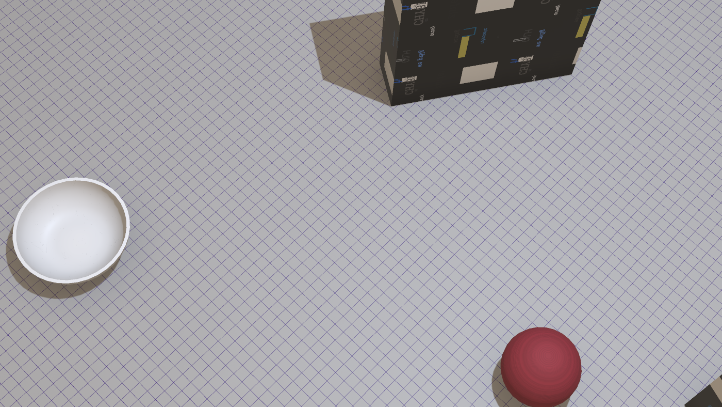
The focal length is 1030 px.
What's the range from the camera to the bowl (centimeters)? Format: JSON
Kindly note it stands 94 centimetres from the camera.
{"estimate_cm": 94}
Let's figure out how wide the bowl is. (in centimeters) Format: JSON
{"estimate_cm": 10.1}
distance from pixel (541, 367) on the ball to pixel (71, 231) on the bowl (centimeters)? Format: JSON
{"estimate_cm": 43.6}
